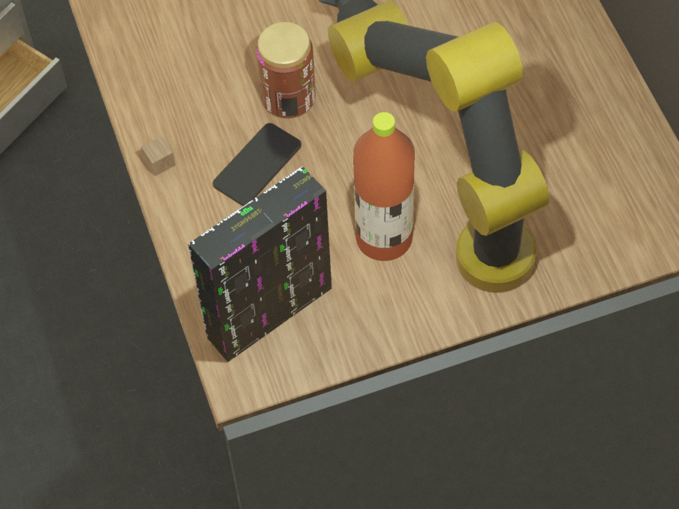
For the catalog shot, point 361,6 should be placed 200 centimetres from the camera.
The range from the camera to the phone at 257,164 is 263 centimetres.
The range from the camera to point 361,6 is 250 centimetres.
